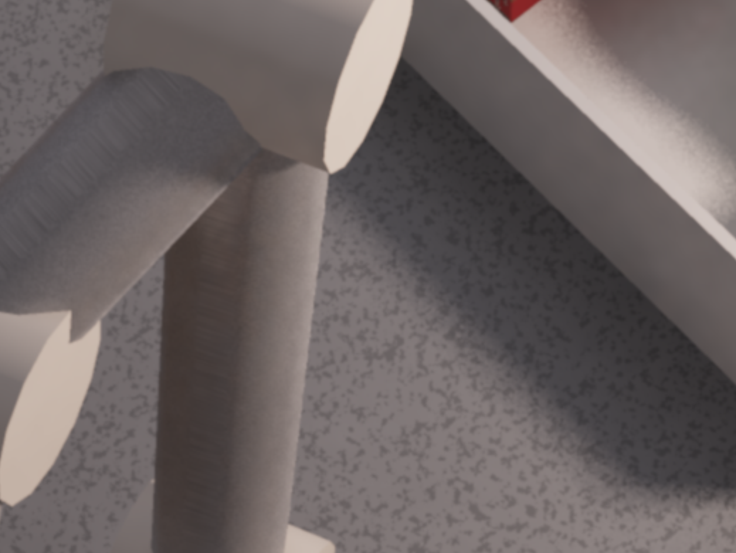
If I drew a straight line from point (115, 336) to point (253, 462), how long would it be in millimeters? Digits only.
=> 318
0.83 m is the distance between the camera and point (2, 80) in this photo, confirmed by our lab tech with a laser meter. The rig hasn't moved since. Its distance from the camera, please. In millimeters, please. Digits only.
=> 830
